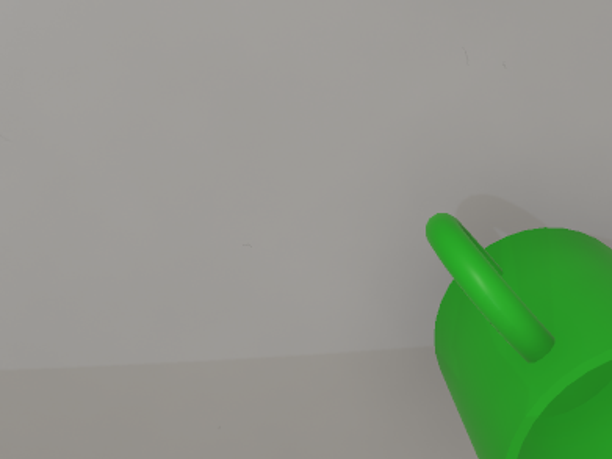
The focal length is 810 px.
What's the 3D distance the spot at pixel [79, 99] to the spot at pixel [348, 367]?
It comes to 12.4 cm.
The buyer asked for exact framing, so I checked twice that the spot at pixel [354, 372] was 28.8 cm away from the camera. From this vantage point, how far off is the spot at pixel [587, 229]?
The camera is 27.5 cm from the spot at pixel [587, 229].
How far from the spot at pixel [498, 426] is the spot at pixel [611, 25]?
I get 13.6 cm.
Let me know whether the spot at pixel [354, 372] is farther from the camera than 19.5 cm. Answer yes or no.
Yes.
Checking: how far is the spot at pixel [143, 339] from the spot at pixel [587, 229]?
It comes to 15.8 cm.
